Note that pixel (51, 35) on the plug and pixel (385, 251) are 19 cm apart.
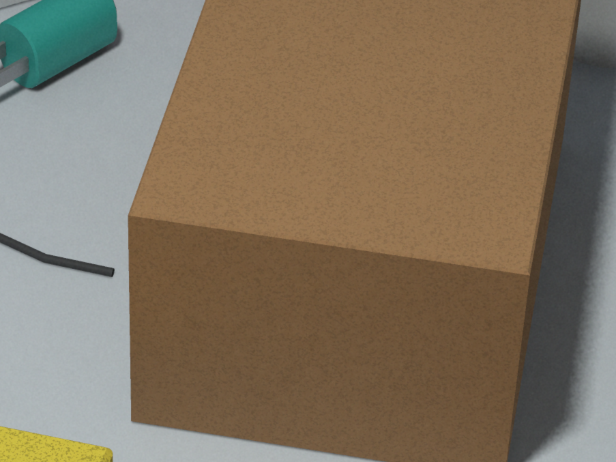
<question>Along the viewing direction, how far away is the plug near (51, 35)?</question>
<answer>78.1 cm</answer>
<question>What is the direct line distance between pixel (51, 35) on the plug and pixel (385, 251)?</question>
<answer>19 cm</answer>
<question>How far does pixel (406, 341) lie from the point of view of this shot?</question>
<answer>64.9 cm</answer>
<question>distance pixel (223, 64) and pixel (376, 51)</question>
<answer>4.2 cm</answer>
